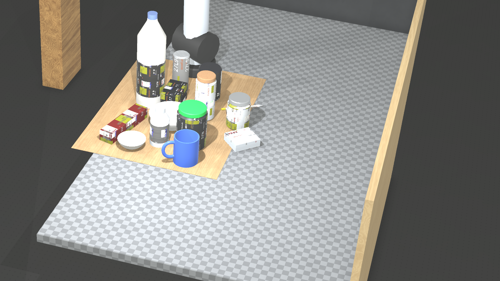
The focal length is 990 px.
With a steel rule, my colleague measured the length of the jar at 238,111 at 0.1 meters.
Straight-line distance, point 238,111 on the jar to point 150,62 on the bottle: 0.3 meters.
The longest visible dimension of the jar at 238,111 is 0.1 meters.
